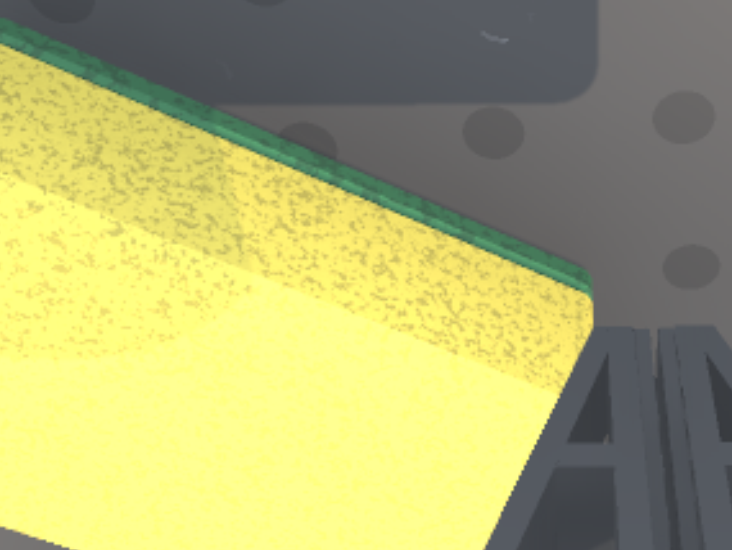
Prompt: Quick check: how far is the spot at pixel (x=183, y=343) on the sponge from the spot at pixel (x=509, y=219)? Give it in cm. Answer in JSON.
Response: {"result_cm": 6.2}

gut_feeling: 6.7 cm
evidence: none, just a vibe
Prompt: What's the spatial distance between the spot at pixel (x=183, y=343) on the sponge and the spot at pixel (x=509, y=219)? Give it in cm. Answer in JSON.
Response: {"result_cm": 6.2}

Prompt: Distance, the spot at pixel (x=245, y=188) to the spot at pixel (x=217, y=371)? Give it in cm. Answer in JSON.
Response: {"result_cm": 2.9}

